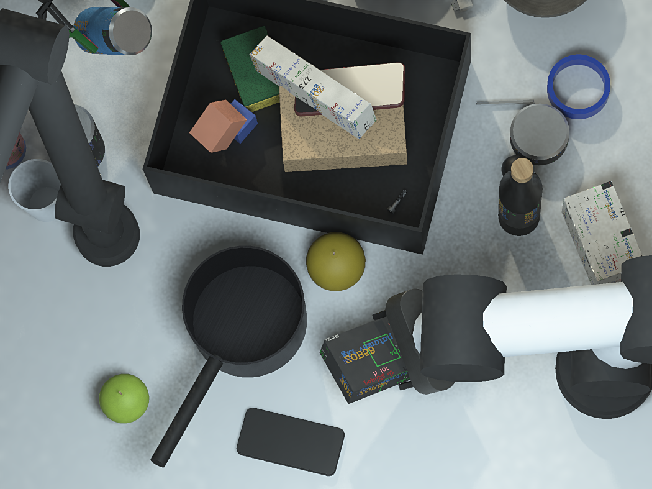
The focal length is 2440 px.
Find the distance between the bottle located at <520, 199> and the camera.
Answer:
around 3.34 m
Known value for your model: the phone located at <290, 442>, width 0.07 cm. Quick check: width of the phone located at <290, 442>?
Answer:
About 0.07 m, going by the photo. Is 0.07 cm a typo?
